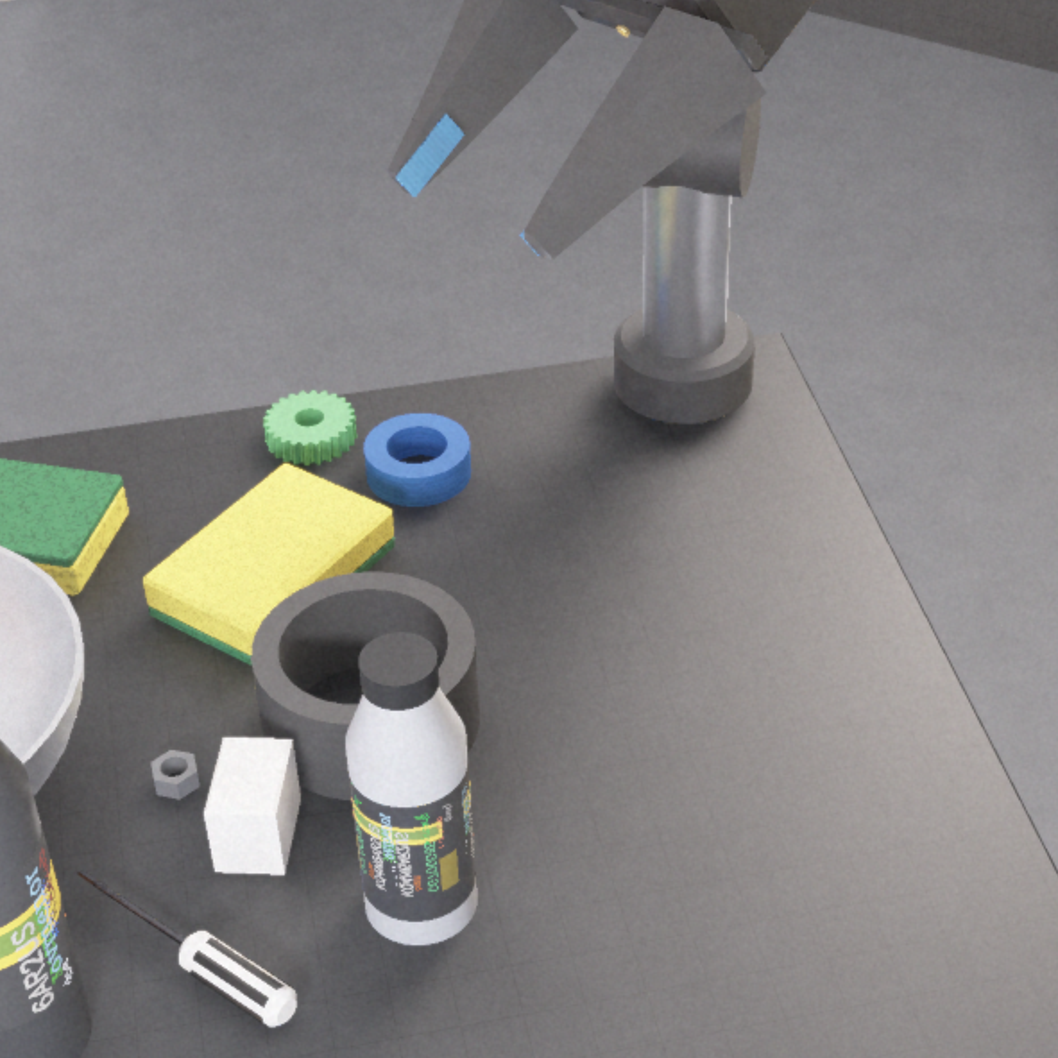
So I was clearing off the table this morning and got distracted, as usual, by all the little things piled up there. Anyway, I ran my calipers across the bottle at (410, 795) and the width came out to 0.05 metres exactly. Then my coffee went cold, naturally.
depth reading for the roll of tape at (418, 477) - 1.2 metres
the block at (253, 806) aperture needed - 0.04 metres
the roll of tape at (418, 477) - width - 0.06 metres
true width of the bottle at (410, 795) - 0.05 metres
